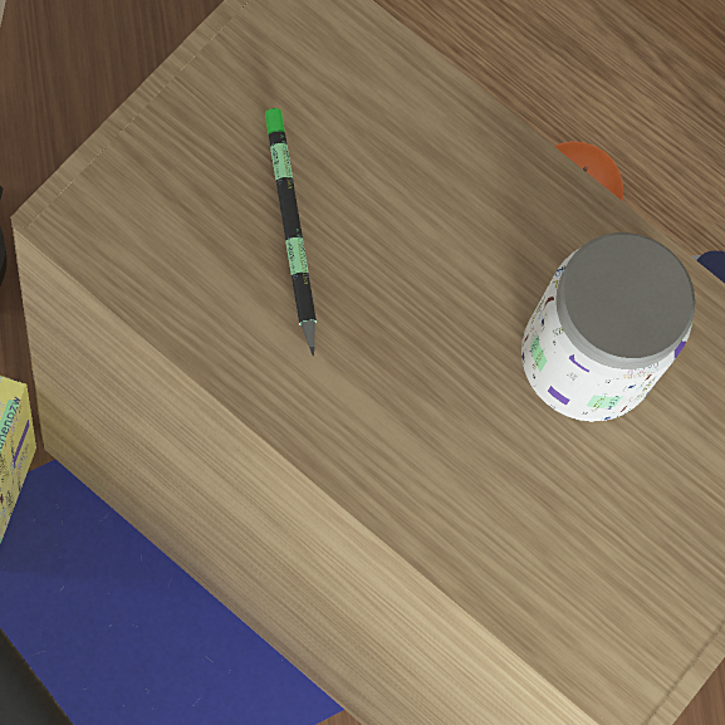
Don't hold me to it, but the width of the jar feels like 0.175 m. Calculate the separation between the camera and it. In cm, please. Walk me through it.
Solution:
Real size ≈ 7.2 cm
Edge pixels: (551, 284), (665, 370)
Size in pixels = sqrt((665 - 551)^2 + (370 - 284)^2) = 143 px
Focal length ≈ 2290 px
Distance = focal length * real size / size in pixels = 2290 * 7.2 / 143 = 115.3 cm
